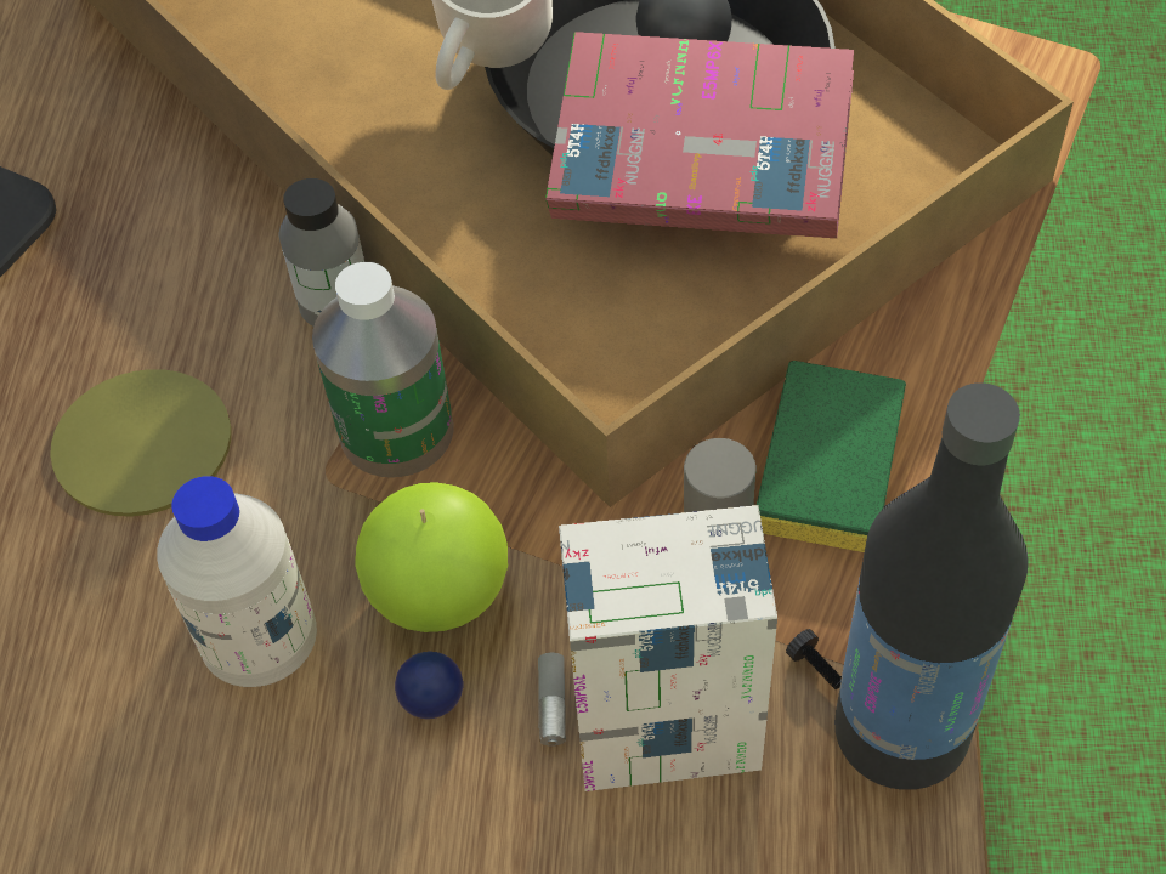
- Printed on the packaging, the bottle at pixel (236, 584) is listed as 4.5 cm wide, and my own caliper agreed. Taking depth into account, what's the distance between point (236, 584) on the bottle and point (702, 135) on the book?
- ~30.1 cm
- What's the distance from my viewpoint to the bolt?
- ~70.7 cm
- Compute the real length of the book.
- ~13.3 cm
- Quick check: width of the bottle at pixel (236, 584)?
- 4.5 cm
